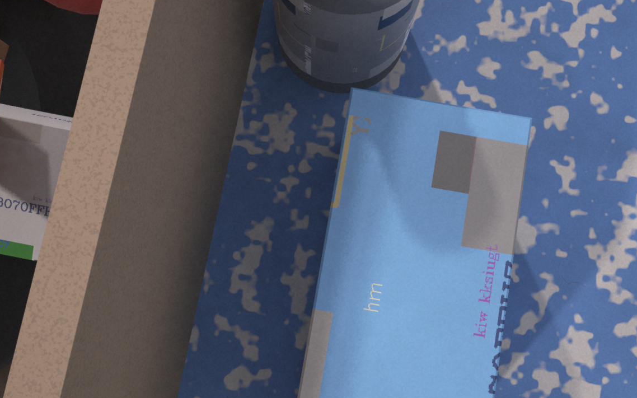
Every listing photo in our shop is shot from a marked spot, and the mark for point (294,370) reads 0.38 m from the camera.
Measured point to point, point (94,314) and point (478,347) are 0.147 m apart.
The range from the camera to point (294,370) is 0.38 m.
